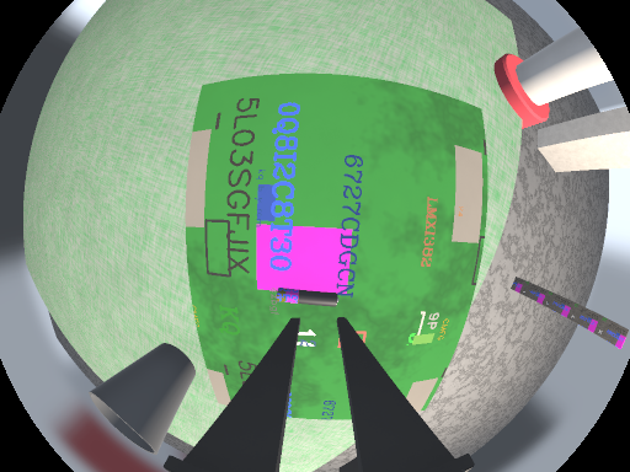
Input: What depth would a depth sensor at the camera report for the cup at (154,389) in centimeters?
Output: 10.8 centimetres.
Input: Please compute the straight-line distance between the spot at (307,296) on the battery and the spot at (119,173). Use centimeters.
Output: 23.1 centimetres.
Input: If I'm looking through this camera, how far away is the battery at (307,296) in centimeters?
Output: 14.6 centimetres.
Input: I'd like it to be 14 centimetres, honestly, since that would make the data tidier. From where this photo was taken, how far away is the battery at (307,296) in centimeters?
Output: 14.6 centimetres.
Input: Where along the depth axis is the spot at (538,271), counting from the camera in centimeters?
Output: 107.4 centimetres.
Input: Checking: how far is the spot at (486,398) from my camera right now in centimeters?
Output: 128.2 centimetres.
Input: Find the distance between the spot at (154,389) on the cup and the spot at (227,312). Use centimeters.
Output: 10.6 centimetres.
